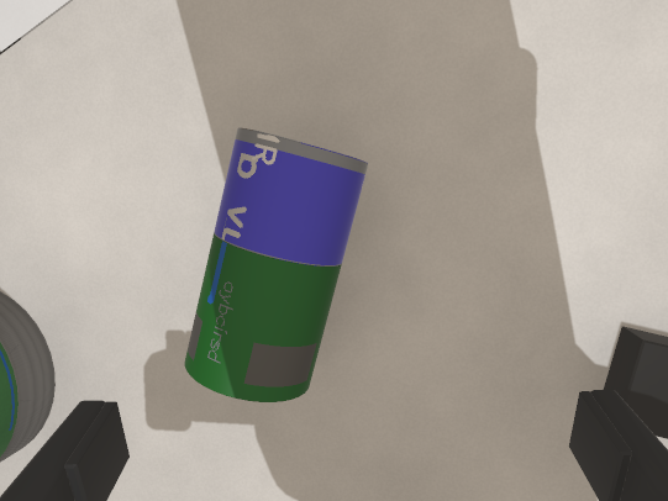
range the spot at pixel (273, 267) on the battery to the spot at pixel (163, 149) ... 61 mm.
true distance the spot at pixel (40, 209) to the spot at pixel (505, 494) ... 163 mm.
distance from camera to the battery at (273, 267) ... 114 mm.
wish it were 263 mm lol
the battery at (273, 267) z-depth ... 114 mm.
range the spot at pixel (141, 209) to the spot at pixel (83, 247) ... 23 mm.
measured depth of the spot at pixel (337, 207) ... 117 mm.
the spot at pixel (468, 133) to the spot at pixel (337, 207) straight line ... 45 mm.
